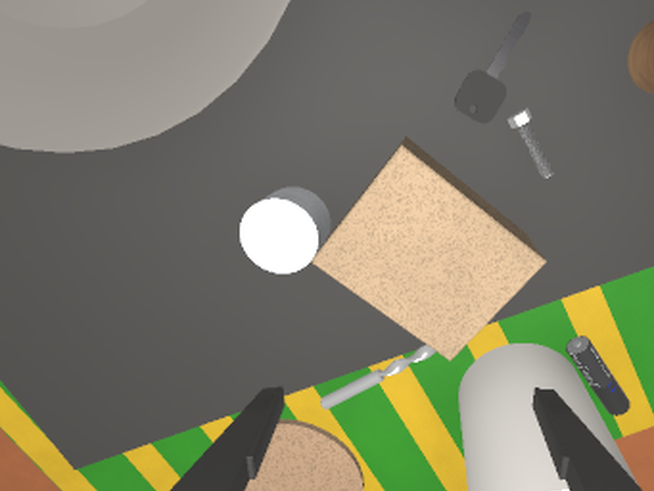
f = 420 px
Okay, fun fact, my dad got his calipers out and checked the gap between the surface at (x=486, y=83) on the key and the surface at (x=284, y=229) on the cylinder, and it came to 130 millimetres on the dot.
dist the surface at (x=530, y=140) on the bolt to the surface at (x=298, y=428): 244 millimetres
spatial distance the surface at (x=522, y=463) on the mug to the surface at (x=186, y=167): 234 millimetres
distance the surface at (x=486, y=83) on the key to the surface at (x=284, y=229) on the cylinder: 130 millimetres
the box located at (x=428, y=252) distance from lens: 195 millimetres
